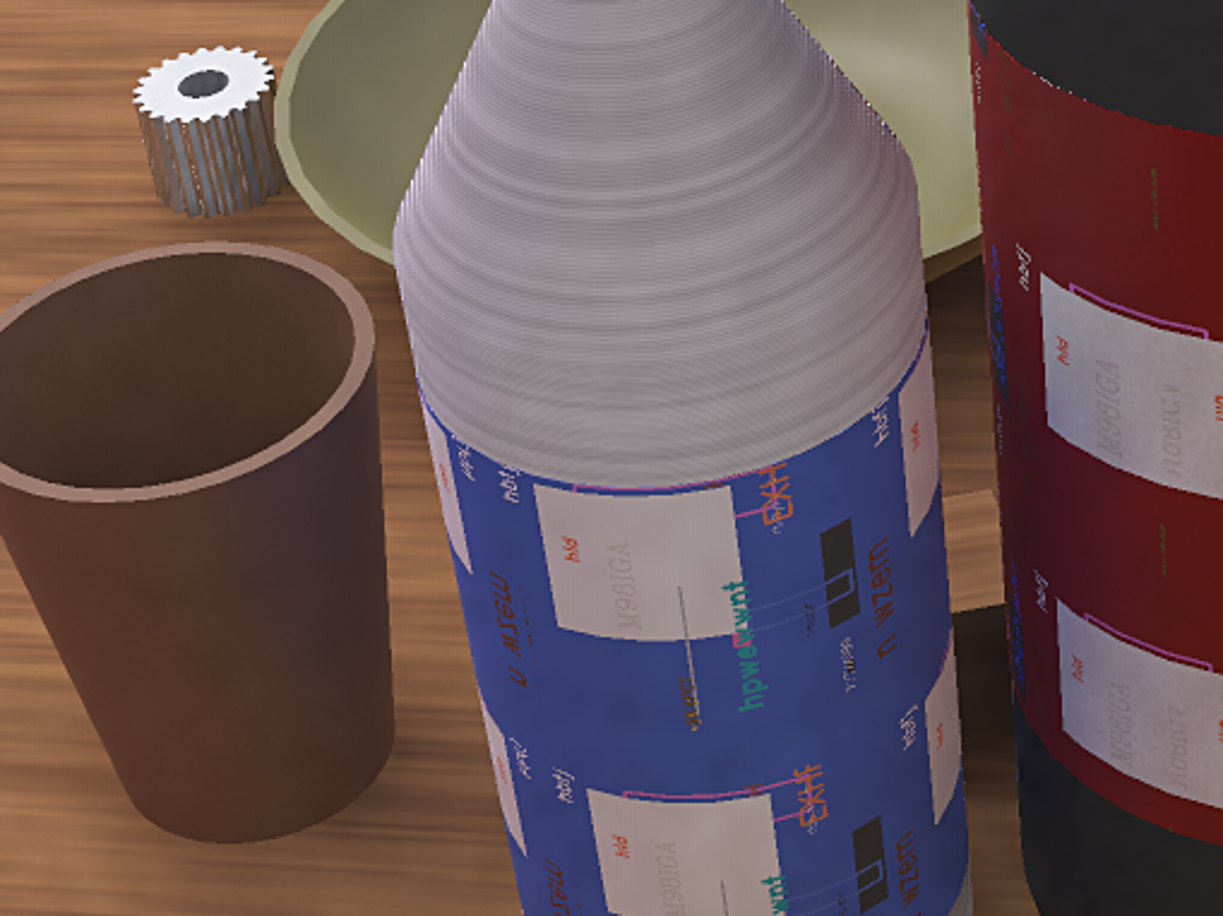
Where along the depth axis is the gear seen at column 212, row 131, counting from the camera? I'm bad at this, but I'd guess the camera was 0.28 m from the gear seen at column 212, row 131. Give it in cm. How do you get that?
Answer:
Physical size ≈ 2.6 cm
Opposite edges: (148, 149), (271, 118)
Size in pixels = √((271 − 148)² + (149 − 118)²) = 127 px
Focal length ≈ 3300 px
Depth = focal length × physical size / size in pixels = 3300 × 2.6 / 127 = 67.6 cm
